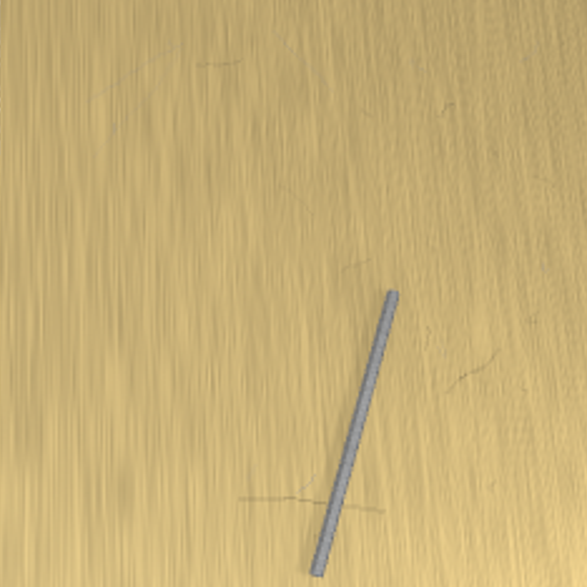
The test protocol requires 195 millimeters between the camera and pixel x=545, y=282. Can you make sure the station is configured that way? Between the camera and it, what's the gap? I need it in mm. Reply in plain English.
Approximately 239 millimeters.

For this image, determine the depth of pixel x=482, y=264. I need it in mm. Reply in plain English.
Maybe 237 millimeters.

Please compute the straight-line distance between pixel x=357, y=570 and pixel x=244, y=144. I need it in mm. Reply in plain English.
Approximately 100 millimeters.

